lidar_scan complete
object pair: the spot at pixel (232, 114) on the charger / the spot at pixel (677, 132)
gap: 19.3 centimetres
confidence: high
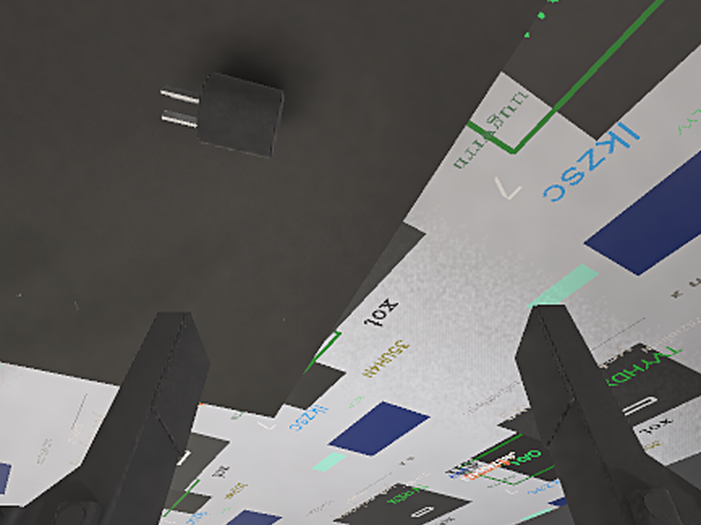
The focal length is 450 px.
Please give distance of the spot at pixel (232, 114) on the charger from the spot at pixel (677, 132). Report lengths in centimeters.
19.3 centimetres
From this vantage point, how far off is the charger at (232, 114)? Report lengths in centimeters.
roughly 16.2 centimetres
